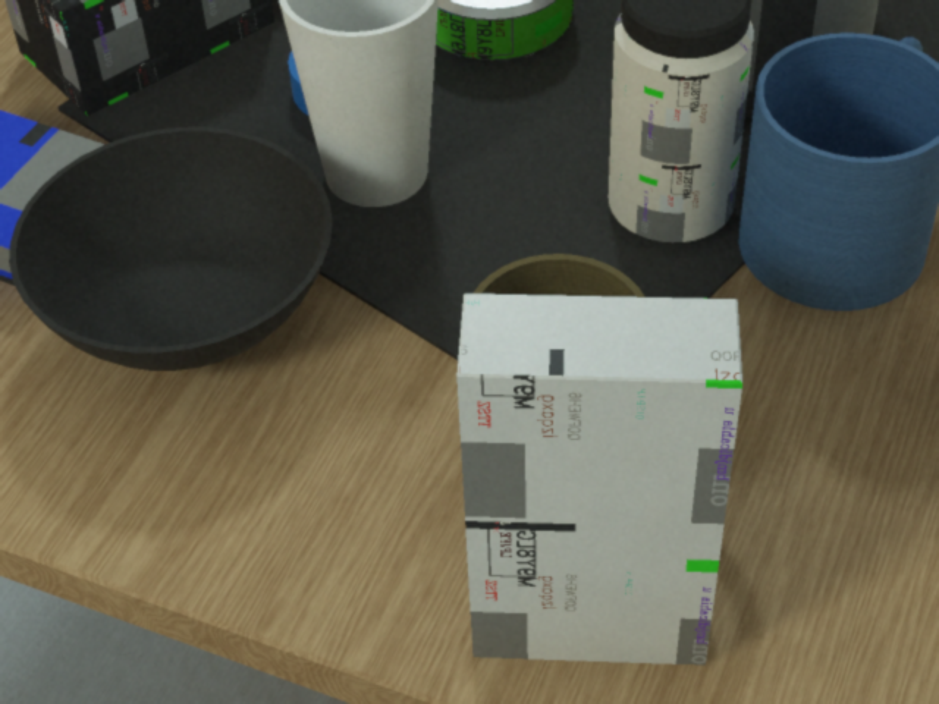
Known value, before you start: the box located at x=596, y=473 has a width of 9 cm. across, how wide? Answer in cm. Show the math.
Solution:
Actual span = 9.0 cm, as given
So the width is 9.0 cm.
